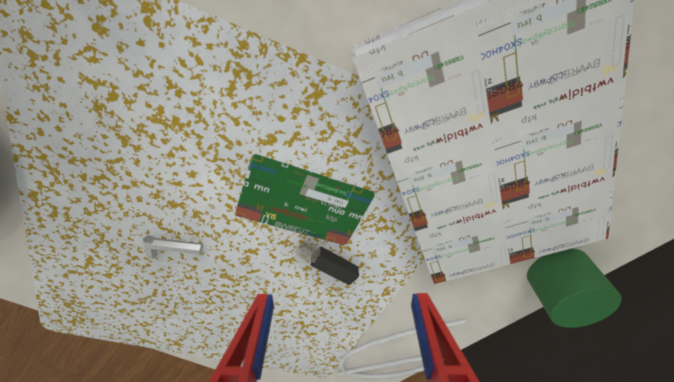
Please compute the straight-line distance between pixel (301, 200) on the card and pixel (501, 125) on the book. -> 5.2 in
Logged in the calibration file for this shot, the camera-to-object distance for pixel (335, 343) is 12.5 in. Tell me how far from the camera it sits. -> 12.5 in
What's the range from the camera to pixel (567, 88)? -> 6.2 in
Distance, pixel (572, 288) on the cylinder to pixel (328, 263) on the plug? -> 6.5 in
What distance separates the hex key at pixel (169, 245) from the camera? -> 9 in
